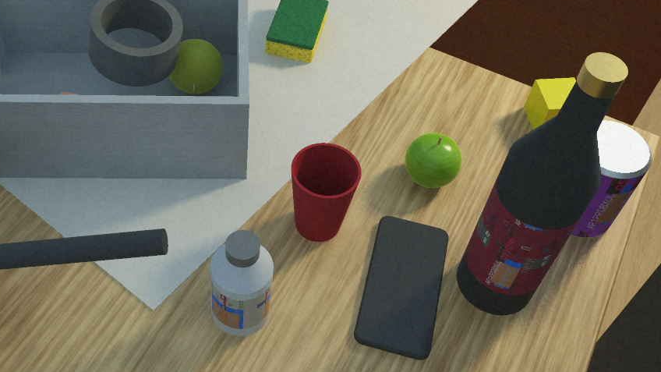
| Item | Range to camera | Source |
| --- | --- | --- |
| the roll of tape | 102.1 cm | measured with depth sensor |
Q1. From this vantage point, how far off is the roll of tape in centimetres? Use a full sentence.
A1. The distance from the camera to the roll of tape is 102.1 cm.

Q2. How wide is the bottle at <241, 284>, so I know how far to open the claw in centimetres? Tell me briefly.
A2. Measured across, the bottle at <241, 284> comes to 6.1 cm.

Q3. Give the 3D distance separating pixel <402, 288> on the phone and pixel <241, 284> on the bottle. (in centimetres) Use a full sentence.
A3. The Euclidean distance from pixel <402, 288> on the phone to pixel <241, 284> on the bottle measures 20.9 cm.

